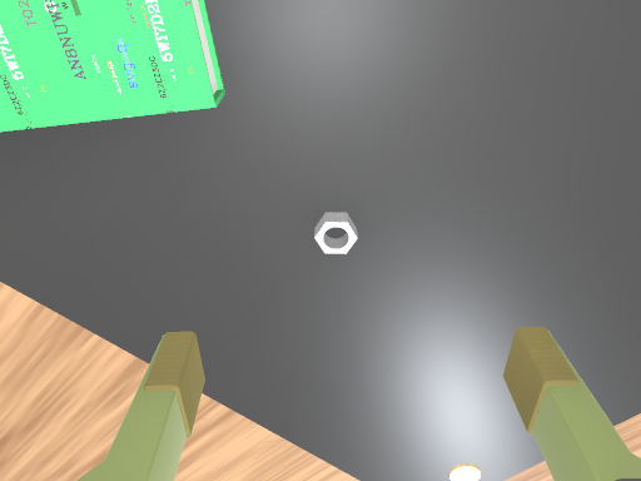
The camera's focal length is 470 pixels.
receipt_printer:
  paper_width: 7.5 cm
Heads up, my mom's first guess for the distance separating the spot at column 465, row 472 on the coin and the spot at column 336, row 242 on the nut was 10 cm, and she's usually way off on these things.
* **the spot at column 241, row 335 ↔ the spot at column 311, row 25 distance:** 15 cm.
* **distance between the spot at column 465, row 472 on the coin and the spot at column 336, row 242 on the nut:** 20 cm.
